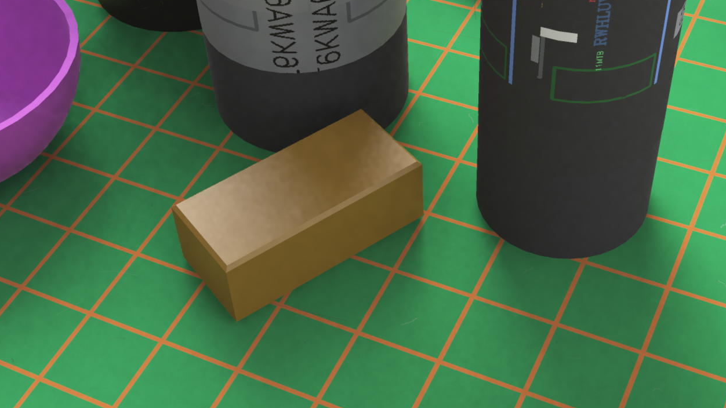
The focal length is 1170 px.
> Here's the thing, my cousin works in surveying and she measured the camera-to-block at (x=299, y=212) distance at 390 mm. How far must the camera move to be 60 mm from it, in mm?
330 mm
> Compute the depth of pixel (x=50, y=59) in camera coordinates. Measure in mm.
465 mm
